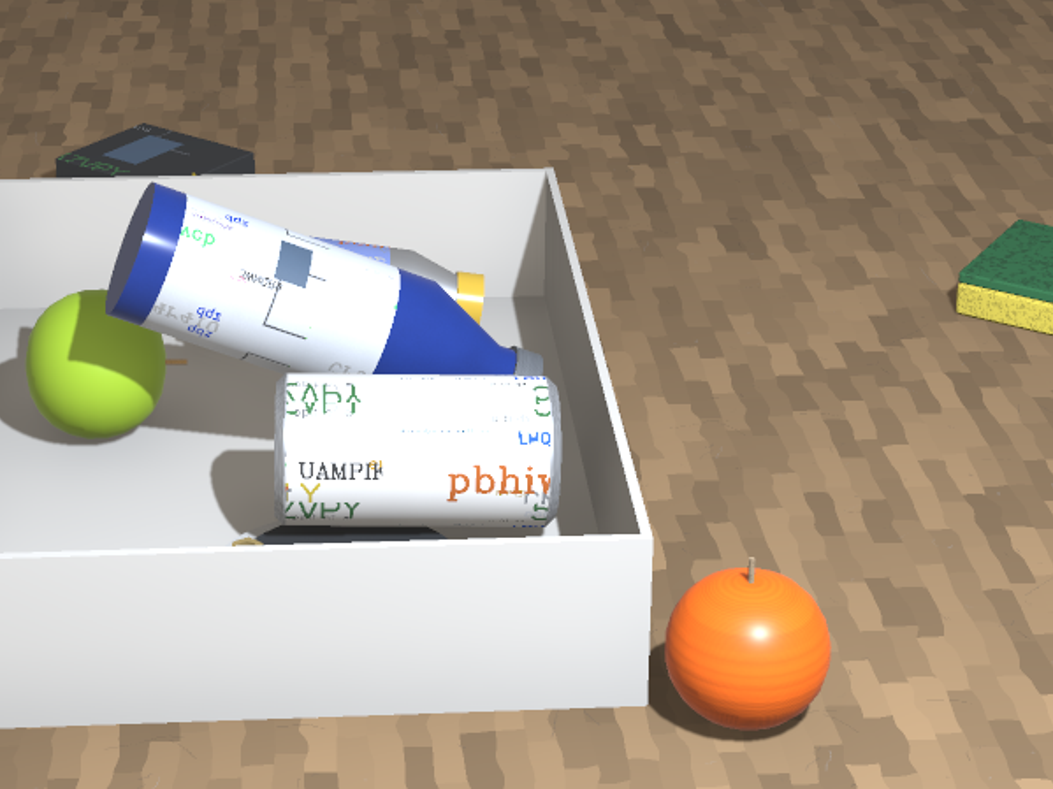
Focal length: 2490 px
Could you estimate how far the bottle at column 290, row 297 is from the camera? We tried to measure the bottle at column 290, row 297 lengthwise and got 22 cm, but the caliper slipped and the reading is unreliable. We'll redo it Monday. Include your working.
Actual size ≈ 18.0 cm
Edges: (121, 245), (498, 375)
Size in pixels = √((498 - 121)² + (375 - 245)²) = 399 px
Depth = focal length × actual size / size in pixels = 2490 × 18.0 / 399 = 112.3 cm
